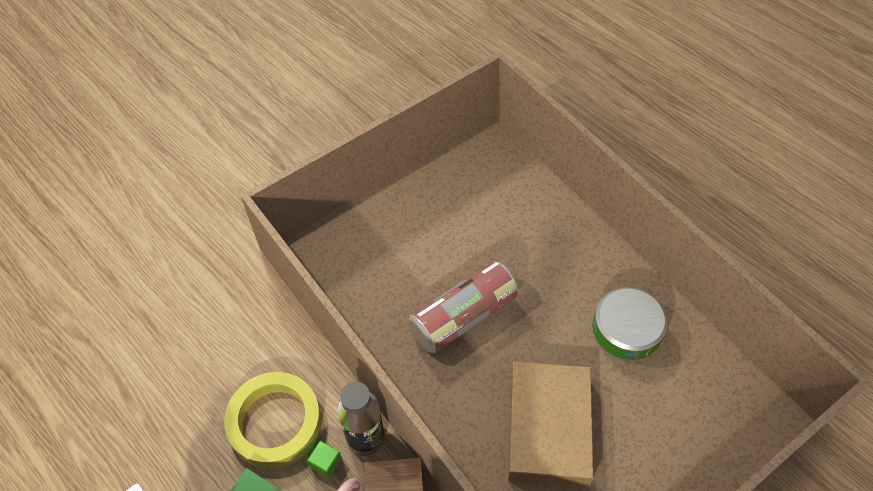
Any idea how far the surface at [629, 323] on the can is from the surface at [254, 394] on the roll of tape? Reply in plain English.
I get 44.8 centimeters.
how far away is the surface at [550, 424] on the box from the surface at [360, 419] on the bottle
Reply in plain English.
It comes to 21.5 centimeters.
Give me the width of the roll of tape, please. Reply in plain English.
Probably around 10.6 centimeters.
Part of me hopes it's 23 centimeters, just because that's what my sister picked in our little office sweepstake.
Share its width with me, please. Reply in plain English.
I'd put it at 10.6 centimeters.
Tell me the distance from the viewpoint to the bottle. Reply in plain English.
81.4 centimeters from the camera.
